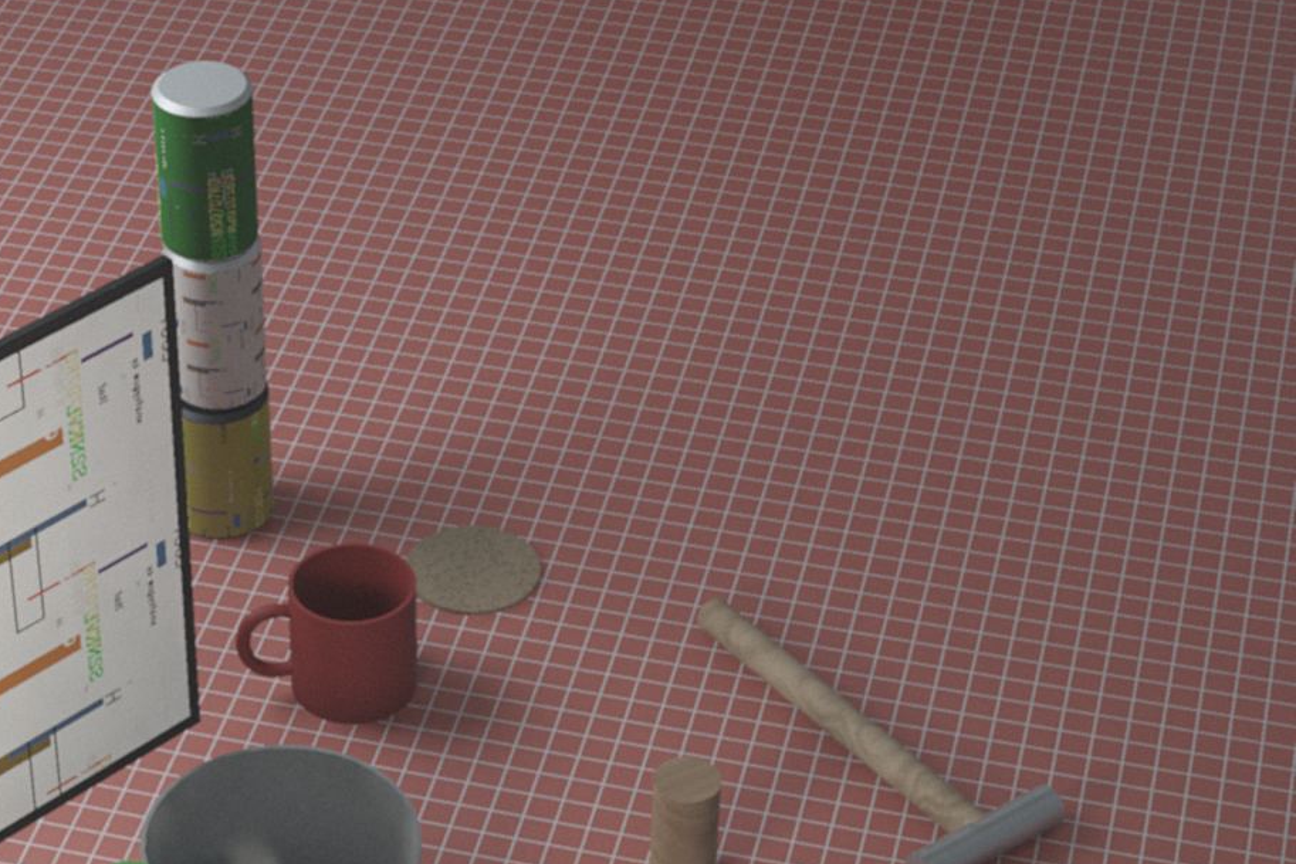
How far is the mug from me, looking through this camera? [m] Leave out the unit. 2.31
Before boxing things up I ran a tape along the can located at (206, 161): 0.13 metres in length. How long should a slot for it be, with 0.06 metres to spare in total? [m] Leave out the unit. 0.19
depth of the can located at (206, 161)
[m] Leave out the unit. 2.25
